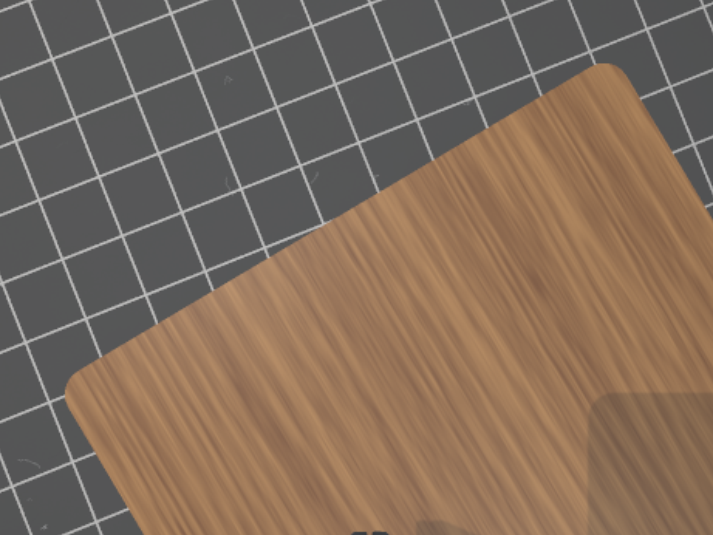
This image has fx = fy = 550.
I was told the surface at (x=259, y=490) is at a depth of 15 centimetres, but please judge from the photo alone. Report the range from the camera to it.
16.9 centimetres
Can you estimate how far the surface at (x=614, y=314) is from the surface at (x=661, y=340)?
1.7 centimetres
